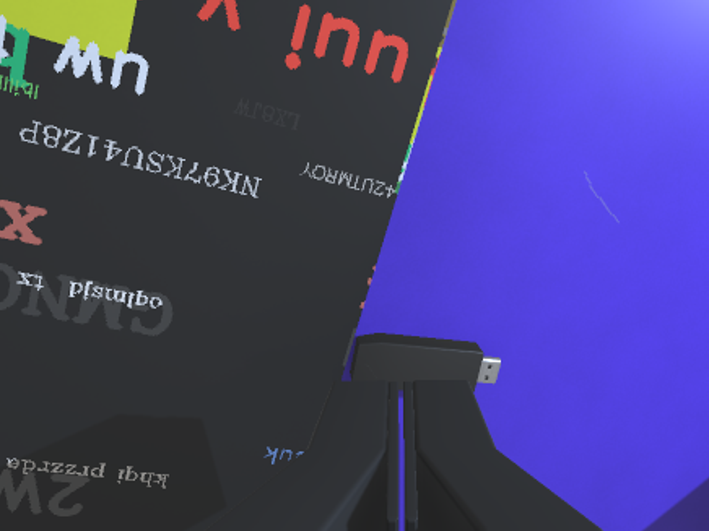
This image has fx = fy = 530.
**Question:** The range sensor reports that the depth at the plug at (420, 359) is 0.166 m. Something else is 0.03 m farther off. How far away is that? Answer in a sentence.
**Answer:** That would be 0.196 m.

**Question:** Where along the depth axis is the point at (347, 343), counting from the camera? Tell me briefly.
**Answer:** 0.136 m from the camera.

